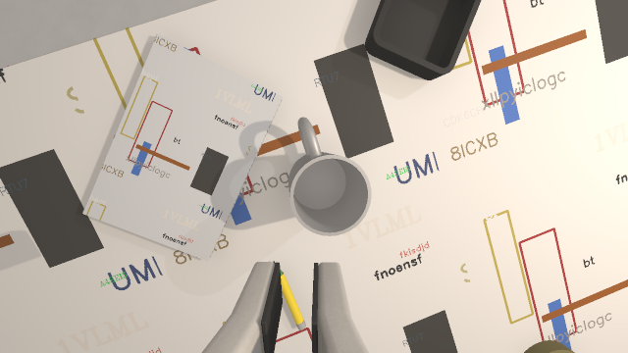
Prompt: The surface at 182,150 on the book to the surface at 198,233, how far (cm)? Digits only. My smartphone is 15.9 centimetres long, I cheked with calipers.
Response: 9

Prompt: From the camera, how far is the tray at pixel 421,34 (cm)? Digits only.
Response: 29.3

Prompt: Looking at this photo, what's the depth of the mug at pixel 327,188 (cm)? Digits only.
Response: 30.2

